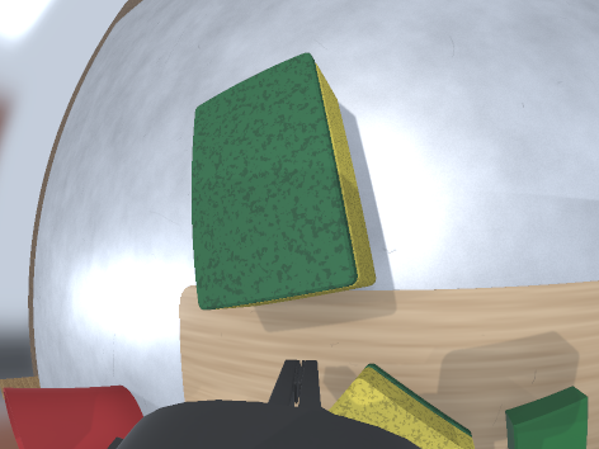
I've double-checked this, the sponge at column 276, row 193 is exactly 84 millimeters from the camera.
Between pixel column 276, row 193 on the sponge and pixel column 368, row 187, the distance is 41 millimeters.
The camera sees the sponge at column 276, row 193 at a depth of 84 millimeters.
